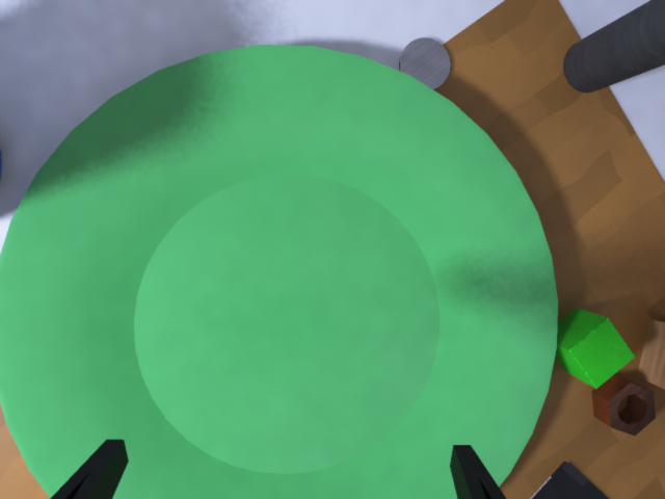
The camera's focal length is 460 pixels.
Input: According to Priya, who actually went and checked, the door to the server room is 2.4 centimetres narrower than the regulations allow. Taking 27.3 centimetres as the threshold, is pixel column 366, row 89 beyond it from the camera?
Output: Nope.
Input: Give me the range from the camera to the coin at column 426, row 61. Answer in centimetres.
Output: 22.7
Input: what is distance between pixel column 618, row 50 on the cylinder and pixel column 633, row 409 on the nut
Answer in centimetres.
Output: 18.5
